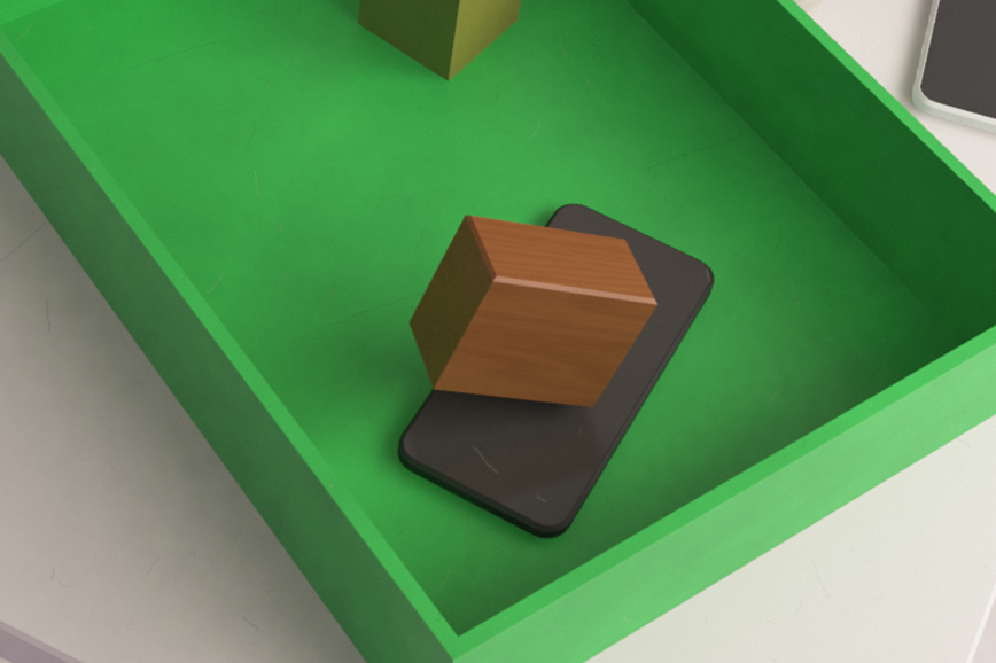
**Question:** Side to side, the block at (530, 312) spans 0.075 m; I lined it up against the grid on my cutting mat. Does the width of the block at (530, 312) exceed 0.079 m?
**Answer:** No.

